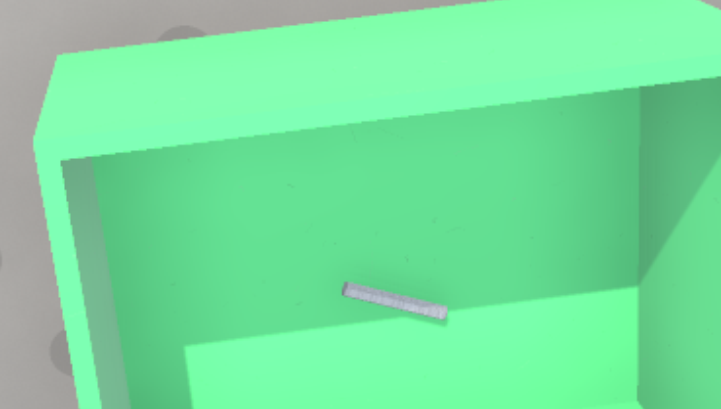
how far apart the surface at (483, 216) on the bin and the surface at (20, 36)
14.1 centimetres
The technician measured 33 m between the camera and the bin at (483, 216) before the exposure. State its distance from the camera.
33 m can't be right. It looks like about 33 centimetres.
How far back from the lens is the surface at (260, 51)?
27.9 centimetres
